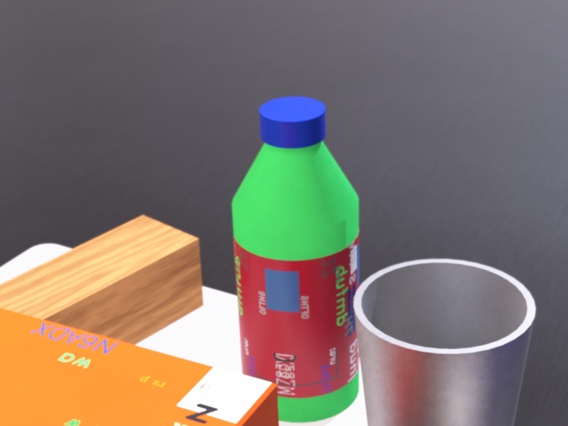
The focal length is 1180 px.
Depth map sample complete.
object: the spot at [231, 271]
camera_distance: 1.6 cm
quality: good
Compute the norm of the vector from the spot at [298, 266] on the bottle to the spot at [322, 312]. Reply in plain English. Around 2.9 cm, point to point.
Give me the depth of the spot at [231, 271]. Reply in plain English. That 1.6 cm doesn't fit this picture. I'd estimate 71.8 cm.
